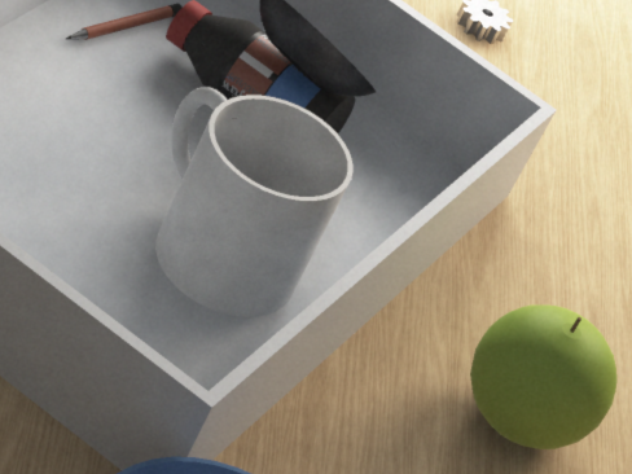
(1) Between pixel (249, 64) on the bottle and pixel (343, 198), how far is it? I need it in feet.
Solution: Roughly 0.3 ft.
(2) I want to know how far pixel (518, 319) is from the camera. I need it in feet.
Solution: About 4.5 ft.
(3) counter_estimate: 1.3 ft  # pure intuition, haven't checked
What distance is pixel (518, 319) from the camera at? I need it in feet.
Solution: 4.5 ft, roughly.
